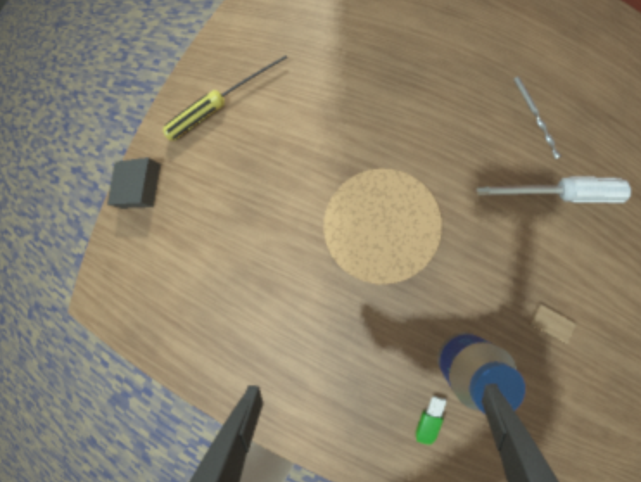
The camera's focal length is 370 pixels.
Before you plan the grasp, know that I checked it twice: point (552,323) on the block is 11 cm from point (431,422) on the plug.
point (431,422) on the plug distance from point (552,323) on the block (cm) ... 11
